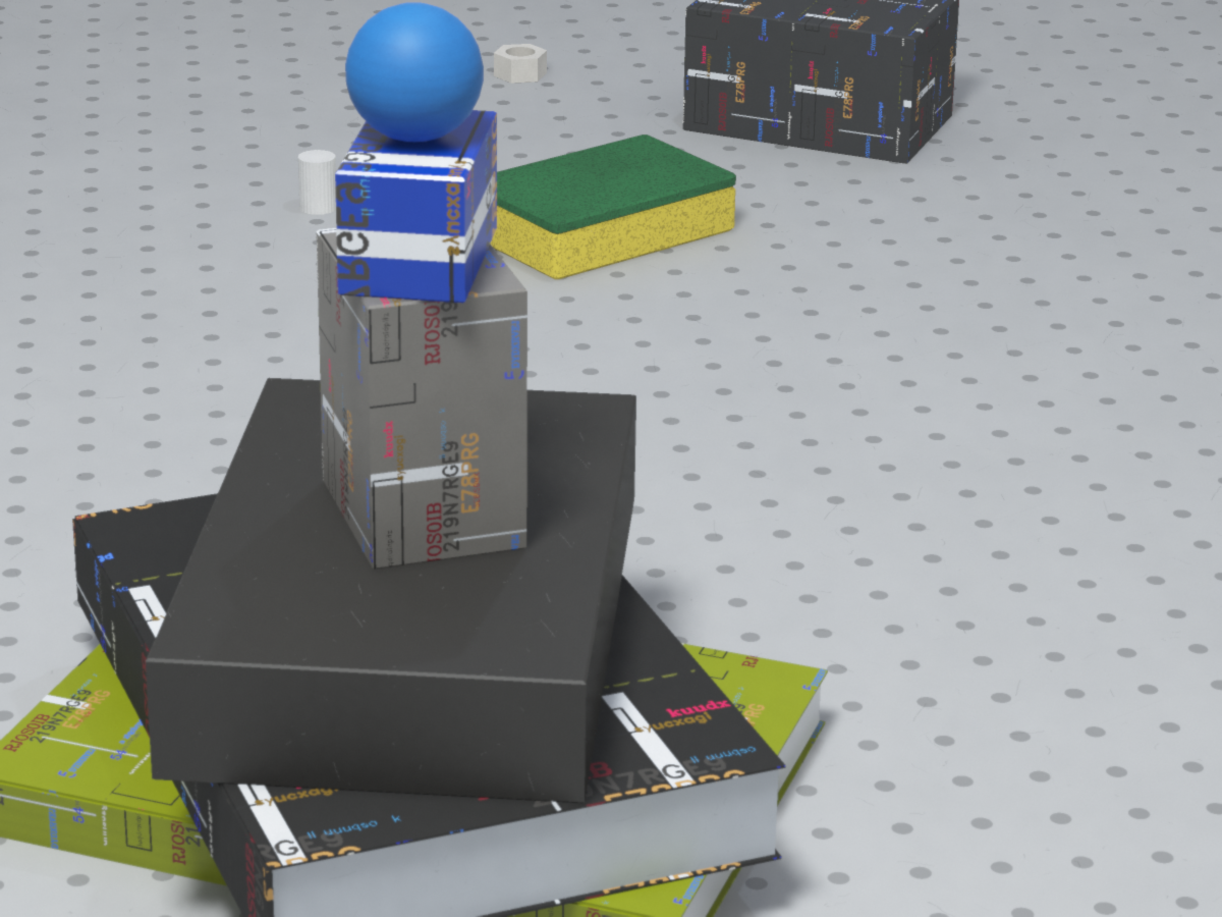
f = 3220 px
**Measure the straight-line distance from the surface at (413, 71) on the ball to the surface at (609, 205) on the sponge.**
544 mm

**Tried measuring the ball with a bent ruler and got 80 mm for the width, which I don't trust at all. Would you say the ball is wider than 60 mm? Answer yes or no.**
no

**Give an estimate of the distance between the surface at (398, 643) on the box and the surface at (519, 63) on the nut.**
817 mm

